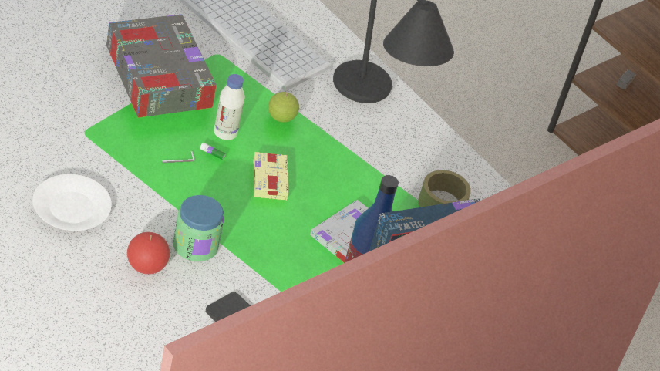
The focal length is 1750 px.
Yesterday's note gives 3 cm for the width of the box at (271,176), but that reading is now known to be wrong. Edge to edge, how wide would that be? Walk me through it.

Depth ≈ 334.0 cm
Edge pixels: (254, 175), (287, 175)
Apparent size = 287 - 254 = 33 px
Real size = depth · apparent size / focal length = 334.0 · 33 / 1750 = 6.3 cm
